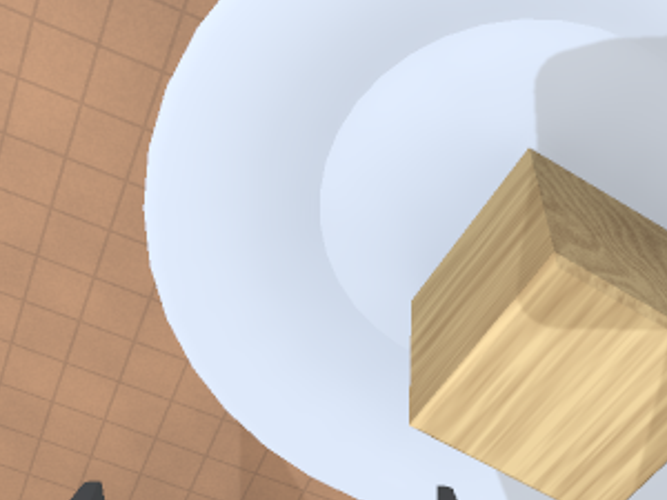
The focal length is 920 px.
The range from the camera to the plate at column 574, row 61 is 0.17 metres.
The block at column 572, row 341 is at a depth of 0.15 metres.
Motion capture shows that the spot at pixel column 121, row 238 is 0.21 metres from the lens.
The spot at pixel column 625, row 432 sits 0.16 metres from the camera.
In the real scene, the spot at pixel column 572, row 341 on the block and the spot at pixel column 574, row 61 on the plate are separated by 0.06 metres, point to point.
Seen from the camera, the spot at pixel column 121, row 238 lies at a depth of 0.21 metres.
